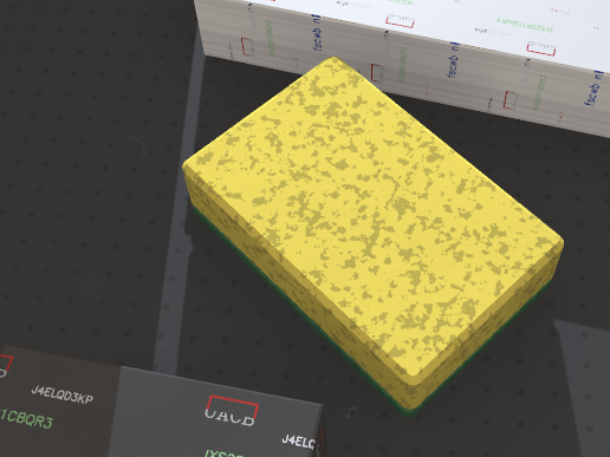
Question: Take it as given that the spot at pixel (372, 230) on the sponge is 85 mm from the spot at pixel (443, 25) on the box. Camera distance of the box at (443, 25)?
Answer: About 347 mm.

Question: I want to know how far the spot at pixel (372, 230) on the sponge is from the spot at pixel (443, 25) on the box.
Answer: 85 mm.

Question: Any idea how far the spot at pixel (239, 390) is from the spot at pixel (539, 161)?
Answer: About 148 mm.

